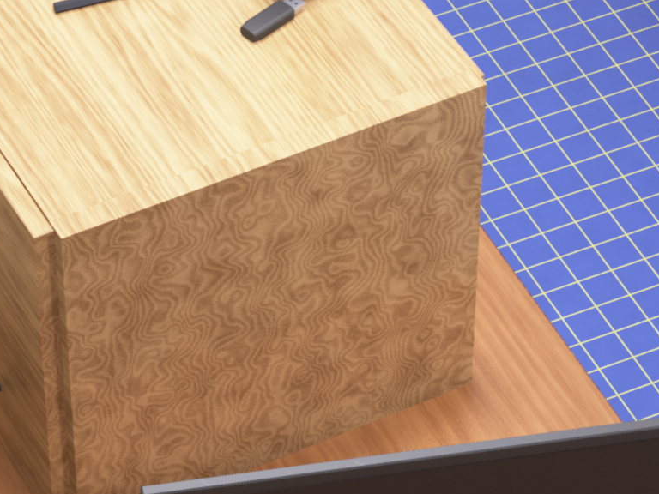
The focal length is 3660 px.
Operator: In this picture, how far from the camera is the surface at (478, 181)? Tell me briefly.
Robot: Roughly 2.49 meters.
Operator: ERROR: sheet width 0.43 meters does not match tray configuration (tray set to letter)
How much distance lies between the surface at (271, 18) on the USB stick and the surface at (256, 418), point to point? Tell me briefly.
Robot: About 0.28 meters apart.
